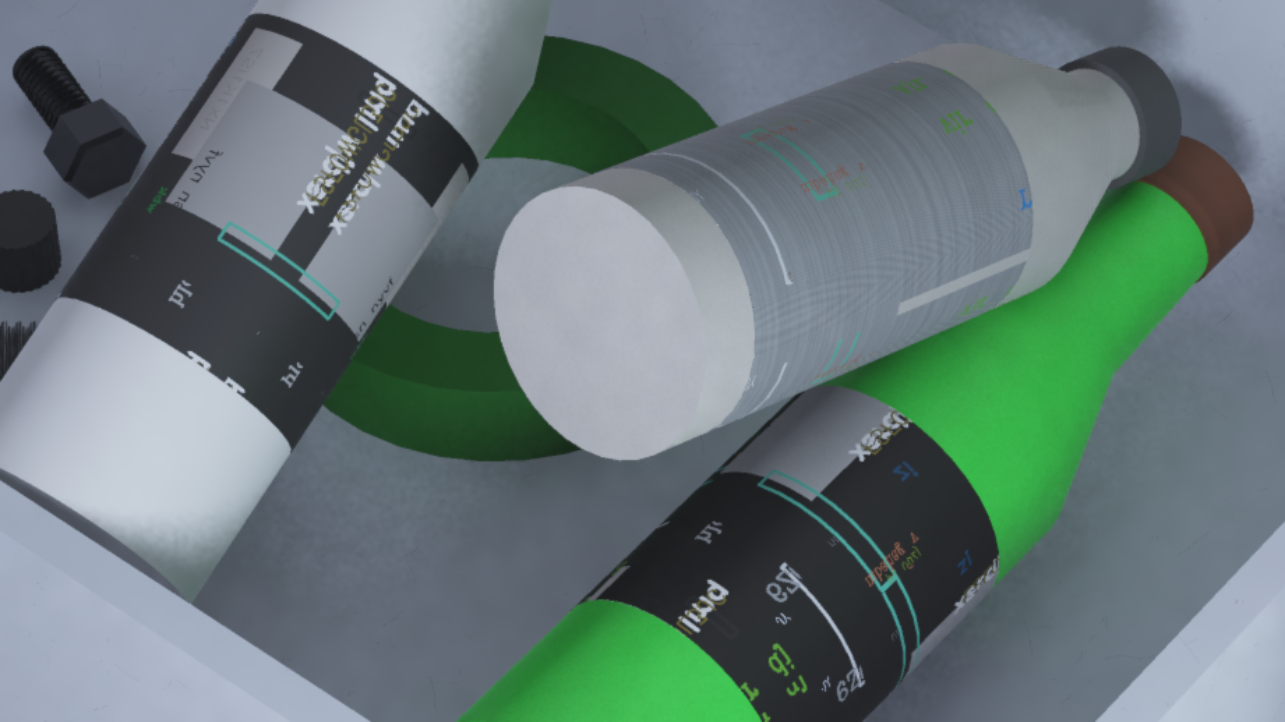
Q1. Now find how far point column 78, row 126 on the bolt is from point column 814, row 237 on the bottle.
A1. Approx. 10 inches

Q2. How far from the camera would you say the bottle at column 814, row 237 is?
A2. Approx. 47 inches

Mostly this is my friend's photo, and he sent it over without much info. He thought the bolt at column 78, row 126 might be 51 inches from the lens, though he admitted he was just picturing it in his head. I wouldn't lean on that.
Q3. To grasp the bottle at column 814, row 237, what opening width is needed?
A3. Approx. 2 inches

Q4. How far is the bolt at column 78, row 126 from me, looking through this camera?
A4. Approx. 53 inches

